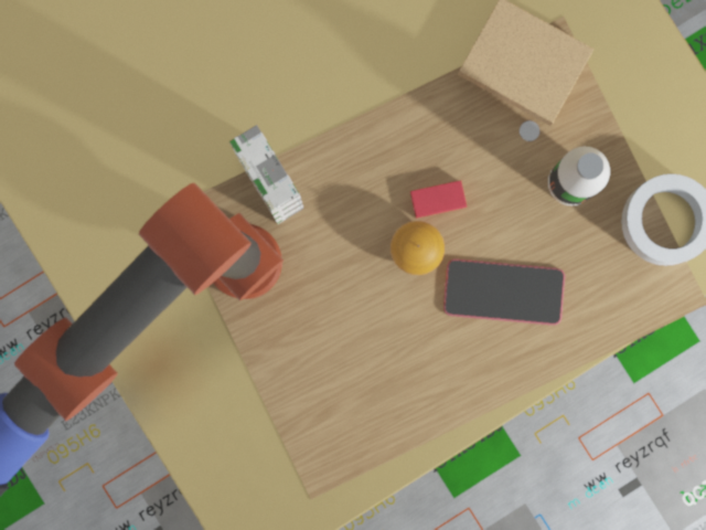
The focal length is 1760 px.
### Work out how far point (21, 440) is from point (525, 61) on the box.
0.81 m

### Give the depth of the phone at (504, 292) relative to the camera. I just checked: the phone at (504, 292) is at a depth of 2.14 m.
2.14 m

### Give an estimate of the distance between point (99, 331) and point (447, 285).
0.6 m

